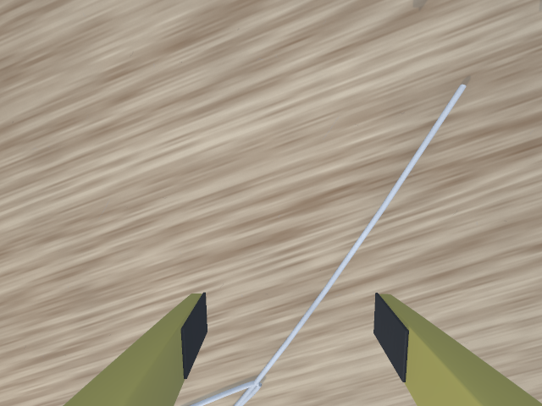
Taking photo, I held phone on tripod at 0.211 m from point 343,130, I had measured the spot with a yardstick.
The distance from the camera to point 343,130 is 0.211 m.
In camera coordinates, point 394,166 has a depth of 0.213 m.
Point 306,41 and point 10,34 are 0.256 m apart.
